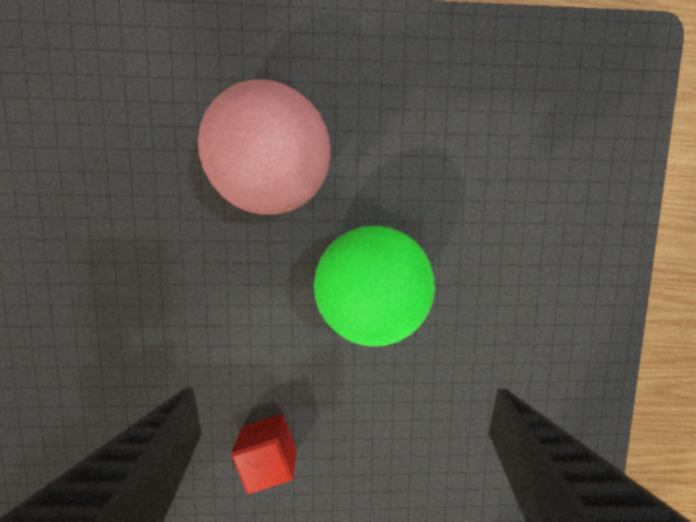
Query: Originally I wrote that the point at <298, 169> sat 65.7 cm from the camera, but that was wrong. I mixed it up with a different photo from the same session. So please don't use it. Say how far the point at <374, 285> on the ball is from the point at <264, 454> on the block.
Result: 11.3 cm.
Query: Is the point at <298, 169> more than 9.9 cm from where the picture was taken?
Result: Yes.
